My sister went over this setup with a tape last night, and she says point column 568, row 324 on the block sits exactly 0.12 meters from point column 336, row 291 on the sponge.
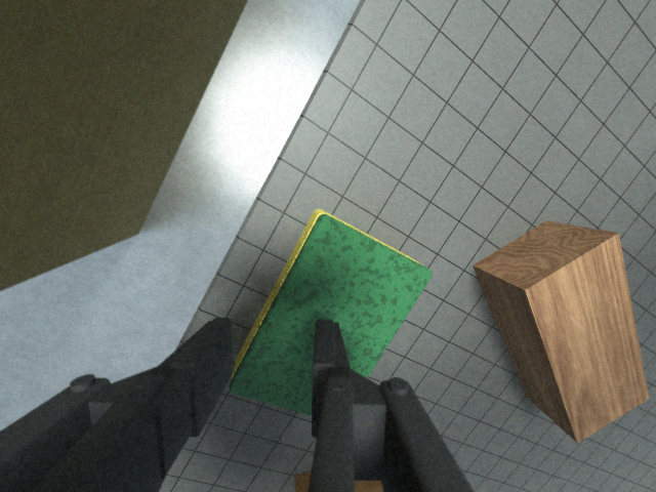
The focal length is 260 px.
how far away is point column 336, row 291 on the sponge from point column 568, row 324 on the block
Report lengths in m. 0.12 meters
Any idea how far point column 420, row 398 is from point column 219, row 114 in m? ~0.939 meters
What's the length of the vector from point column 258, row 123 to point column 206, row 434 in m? ~0.891 meters
